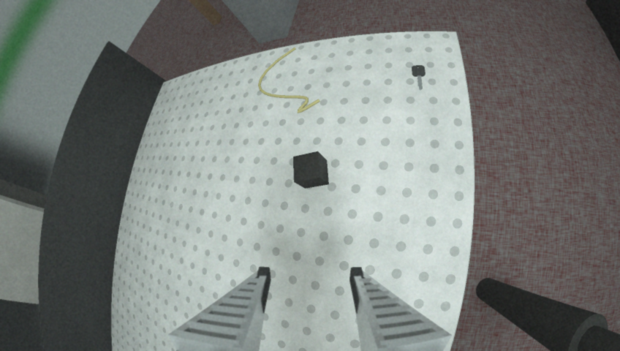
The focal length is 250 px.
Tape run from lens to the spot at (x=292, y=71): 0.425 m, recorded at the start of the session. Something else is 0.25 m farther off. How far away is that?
0.675 m
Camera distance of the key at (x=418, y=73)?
0.325 m
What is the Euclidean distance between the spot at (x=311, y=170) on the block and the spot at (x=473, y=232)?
0.673 m
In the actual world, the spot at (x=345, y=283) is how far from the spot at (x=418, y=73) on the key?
0.31 m
